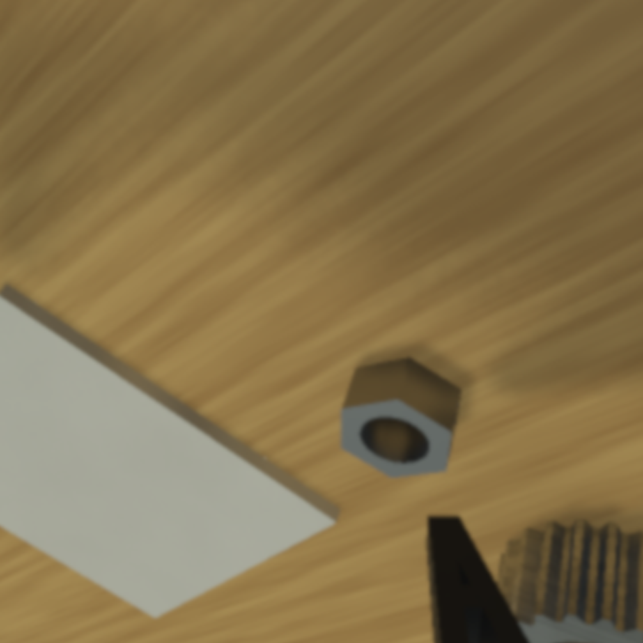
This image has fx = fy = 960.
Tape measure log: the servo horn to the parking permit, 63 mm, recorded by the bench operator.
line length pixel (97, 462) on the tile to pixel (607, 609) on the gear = 92 mm
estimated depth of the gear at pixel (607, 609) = 143 mm
